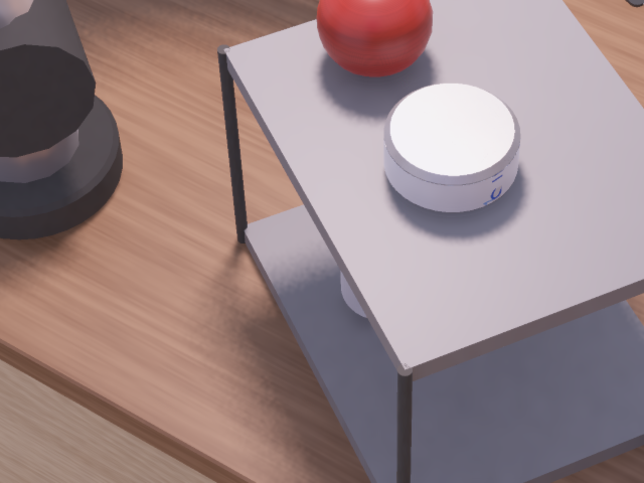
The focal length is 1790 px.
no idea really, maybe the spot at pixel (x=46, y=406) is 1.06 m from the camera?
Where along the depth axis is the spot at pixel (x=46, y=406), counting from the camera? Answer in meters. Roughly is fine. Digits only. 2.29
